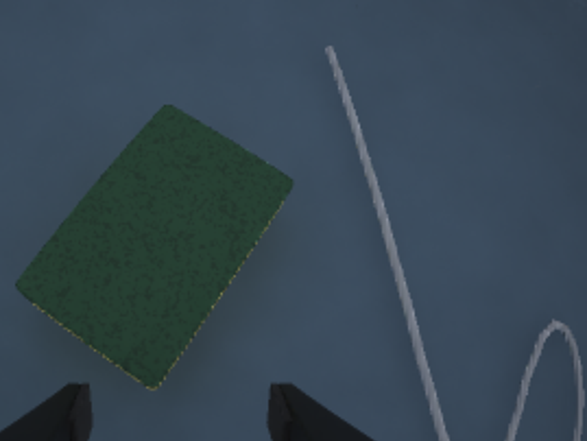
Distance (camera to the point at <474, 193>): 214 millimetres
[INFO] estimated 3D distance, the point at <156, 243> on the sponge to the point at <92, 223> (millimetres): 21
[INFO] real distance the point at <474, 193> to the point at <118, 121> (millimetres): 162
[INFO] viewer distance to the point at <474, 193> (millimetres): 214
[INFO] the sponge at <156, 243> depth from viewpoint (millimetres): 136
